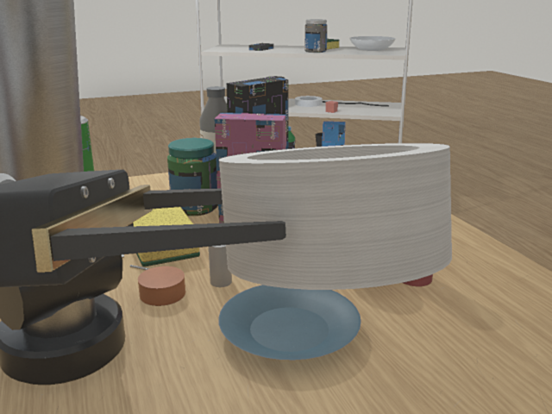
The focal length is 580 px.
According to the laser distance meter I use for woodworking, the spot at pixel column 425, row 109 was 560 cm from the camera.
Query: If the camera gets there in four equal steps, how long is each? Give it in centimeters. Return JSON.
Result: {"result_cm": 140}
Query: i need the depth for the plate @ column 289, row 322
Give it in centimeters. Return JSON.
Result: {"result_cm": 72.2}
